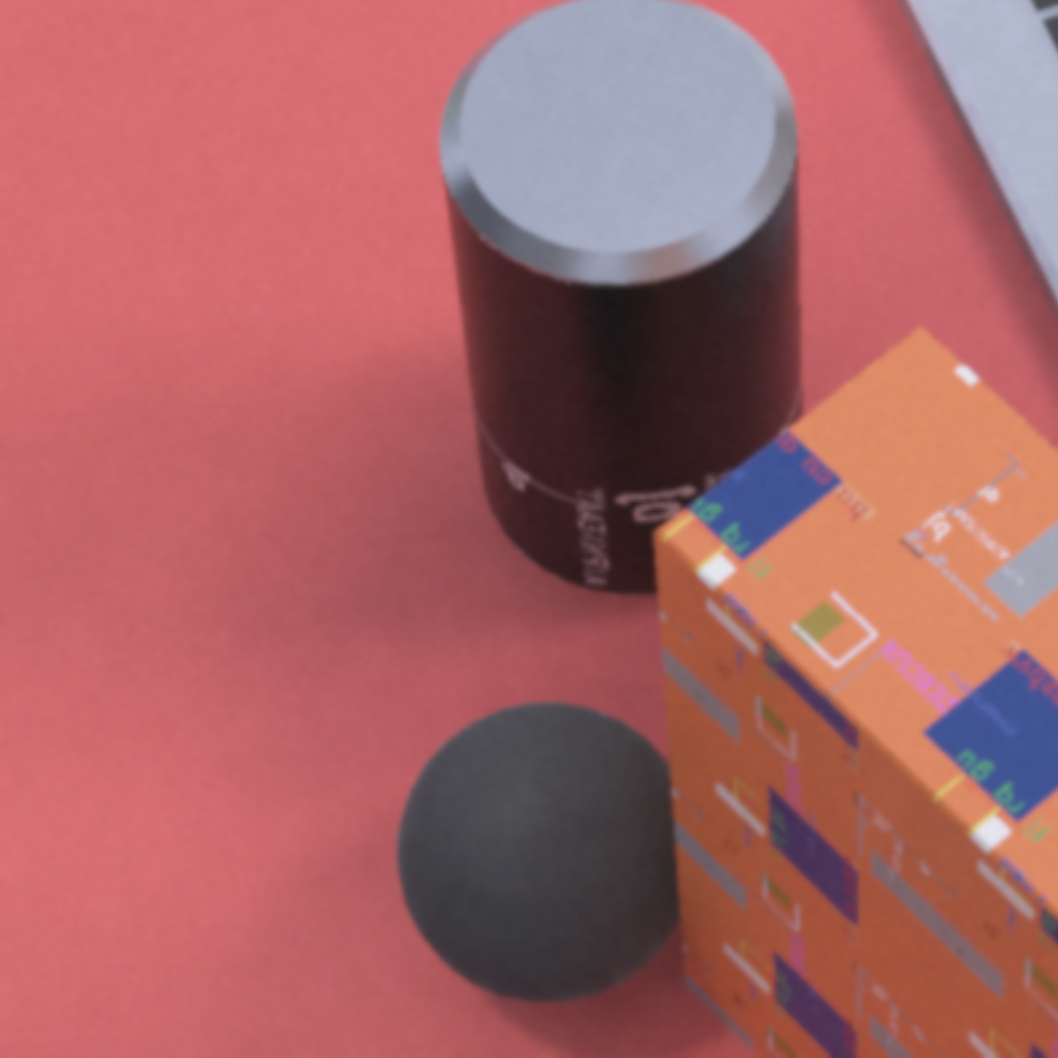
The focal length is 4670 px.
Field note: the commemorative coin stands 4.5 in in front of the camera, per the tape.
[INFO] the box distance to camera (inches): 28.8
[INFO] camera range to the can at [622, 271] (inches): 33.2
